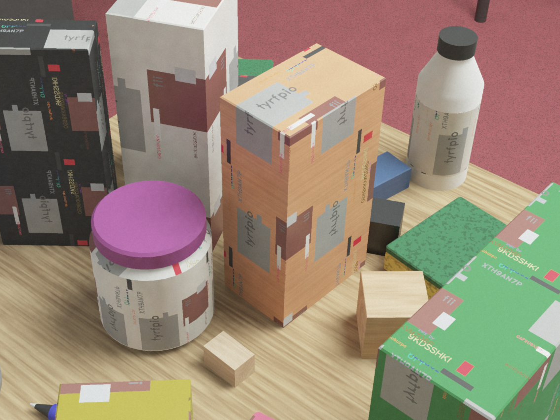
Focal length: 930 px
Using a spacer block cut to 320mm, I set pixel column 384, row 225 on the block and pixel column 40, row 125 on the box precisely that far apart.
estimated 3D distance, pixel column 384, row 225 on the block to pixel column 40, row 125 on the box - 320mm
